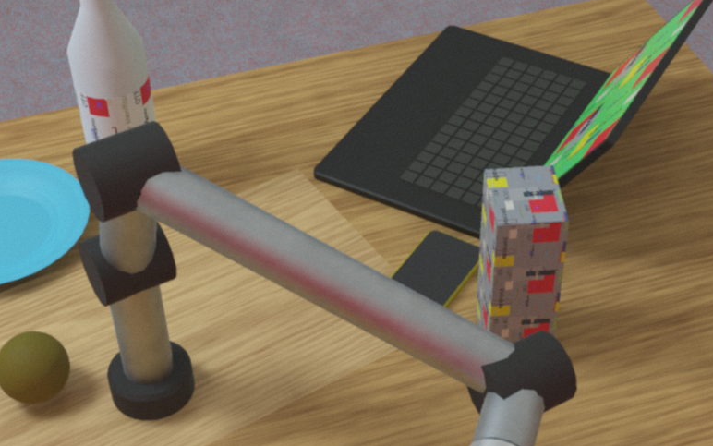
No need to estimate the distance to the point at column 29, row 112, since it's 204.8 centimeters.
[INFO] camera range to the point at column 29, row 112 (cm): 204.8
